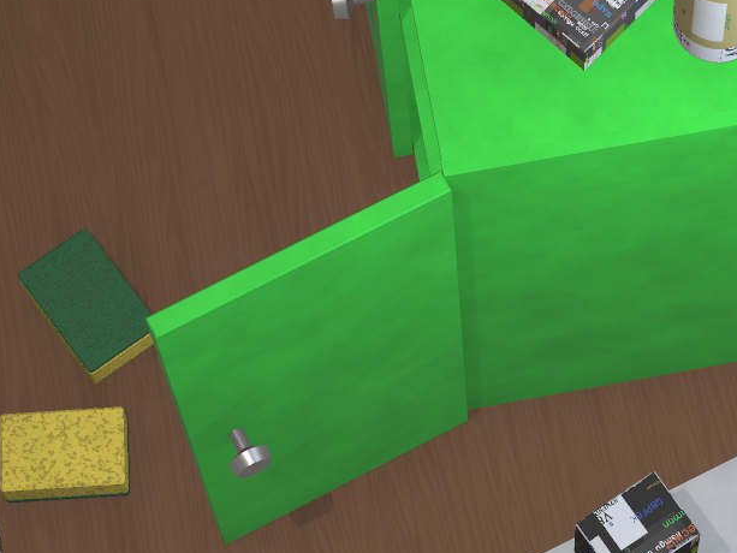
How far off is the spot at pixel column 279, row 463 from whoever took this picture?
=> 2.19 m.
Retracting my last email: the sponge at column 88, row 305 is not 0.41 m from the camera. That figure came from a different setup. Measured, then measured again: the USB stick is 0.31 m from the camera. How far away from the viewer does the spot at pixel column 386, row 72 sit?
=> 2.24 m.
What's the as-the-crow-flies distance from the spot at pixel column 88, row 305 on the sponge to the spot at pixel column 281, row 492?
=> 0.21 m.
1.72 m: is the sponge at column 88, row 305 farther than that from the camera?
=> Yep.
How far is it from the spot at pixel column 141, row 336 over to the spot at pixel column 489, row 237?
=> 0.4 m.
